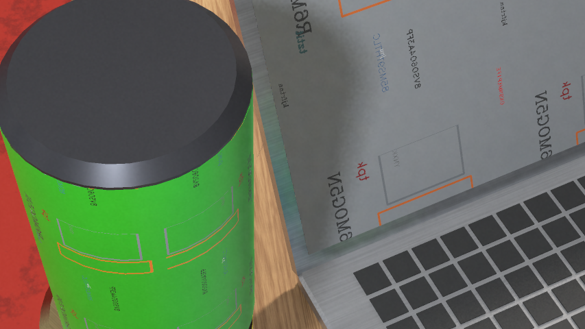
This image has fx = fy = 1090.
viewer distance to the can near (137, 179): 25.7 centimeters
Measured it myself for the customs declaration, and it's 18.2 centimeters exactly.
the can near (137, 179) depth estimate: 18.2 centimeters
